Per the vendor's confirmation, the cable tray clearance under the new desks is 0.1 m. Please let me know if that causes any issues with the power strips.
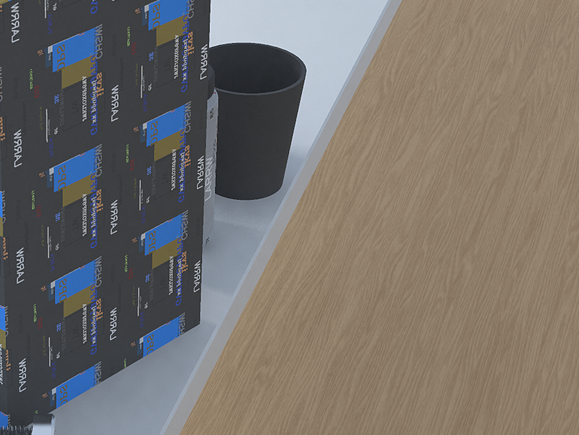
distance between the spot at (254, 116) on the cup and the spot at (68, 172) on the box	0.3 m
